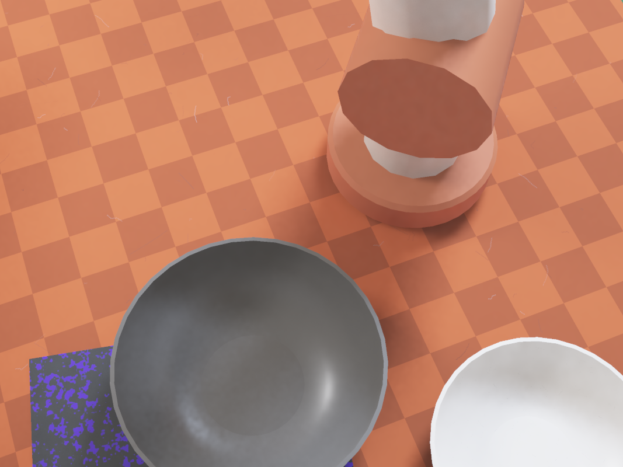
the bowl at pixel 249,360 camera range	25.5 inches.
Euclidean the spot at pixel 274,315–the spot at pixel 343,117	7.1 inches.
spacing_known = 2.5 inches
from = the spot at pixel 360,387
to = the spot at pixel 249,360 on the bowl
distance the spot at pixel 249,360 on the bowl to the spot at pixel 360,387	2.5 inches.
